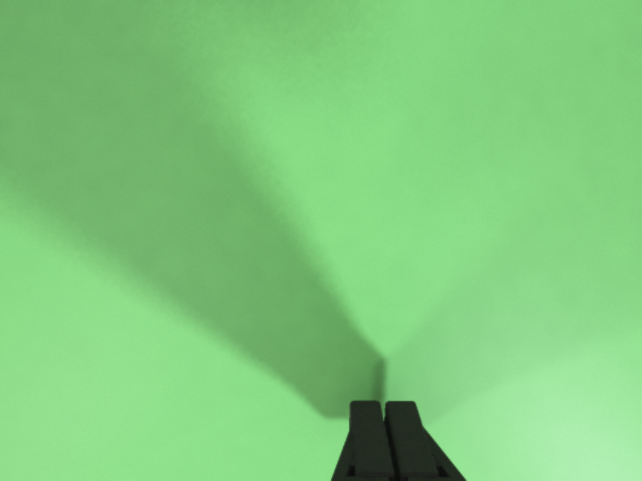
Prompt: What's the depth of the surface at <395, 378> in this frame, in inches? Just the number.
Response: 3.8

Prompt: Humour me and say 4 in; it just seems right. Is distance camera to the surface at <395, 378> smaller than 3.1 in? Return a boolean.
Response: False

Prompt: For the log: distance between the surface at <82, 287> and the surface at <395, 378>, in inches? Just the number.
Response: 2.9

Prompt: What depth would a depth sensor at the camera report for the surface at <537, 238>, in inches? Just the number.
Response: 3.4

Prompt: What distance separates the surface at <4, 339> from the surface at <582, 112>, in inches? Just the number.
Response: 5.2

